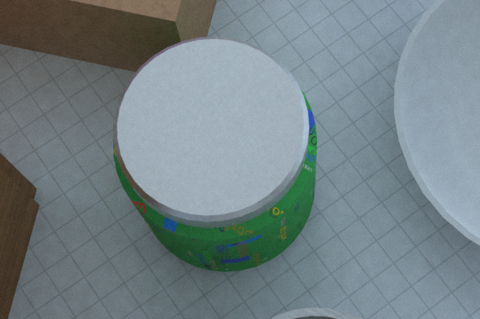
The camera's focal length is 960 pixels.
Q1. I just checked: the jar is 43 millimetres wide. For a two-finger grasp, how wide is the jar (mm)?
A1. 43 millimetres

